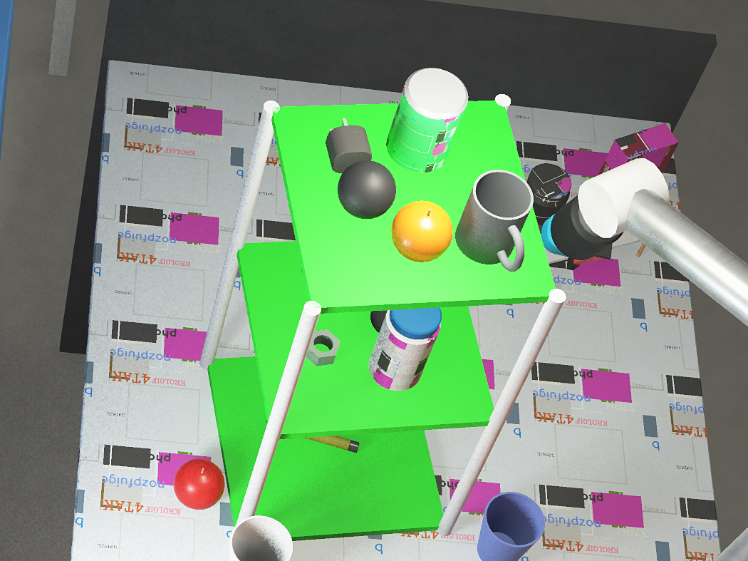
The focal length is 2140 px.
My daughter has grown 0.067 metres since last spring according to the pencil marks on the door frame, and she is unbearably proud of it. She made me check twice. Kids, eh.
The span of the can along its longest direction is 0.13 metres.
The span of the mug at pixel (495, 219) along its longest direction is 0.11 metres.
